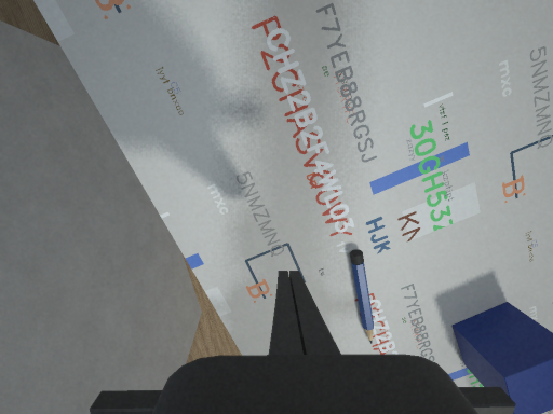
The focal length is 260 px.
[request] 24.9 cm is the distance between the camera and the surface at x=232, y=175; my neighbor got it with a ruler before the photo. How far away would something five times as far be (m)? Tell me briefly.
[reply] That would be 1.245 m.
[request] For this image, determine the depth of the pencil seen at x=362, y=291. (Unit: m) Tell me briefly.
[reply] 0.282 m.
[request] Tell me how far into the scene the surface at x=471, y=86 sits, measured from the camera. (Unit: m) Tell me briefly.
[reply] The depth is 0.241 m.
